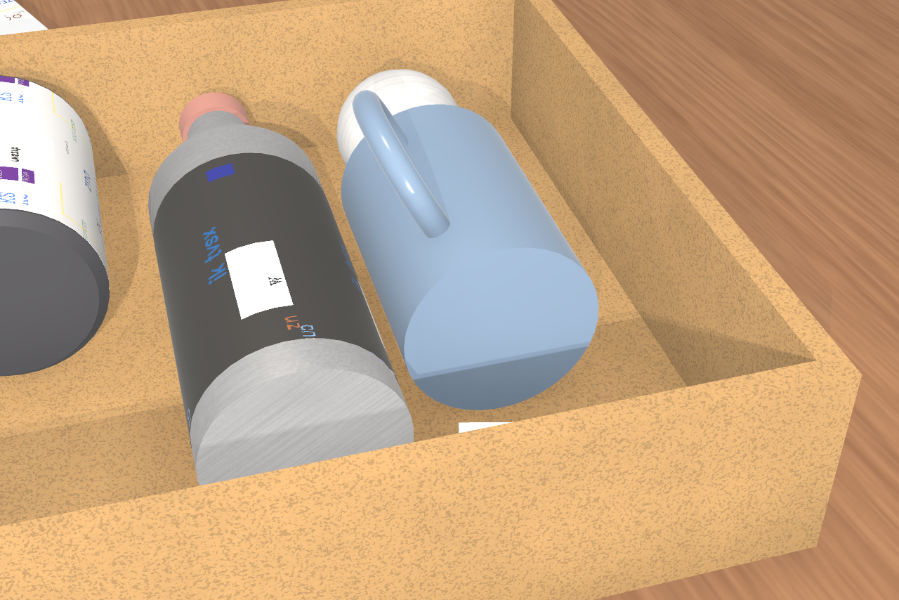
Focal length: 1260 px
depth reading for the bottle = 40.1 cm.
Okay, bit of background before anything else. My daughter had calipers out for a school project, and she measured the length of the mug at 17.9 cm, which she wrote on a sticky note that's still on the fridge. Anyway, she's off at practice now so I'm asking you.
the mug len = 17.9 cm.
